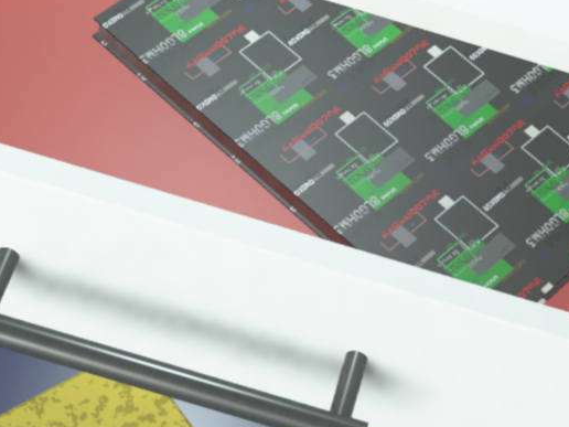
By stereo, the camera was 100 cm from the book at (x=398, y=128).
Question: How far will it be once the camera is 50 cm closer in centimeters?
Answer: 50 cm

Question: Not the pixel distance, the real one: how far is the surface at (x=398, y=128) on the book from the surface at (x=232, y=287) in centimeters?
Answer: 19.8 cm

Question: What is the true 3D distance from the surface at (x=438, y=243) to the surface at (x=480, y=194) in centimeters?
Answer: 4.2 cm

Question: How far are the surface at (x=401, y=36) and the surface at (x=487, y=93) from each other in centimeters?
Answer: 6 cm

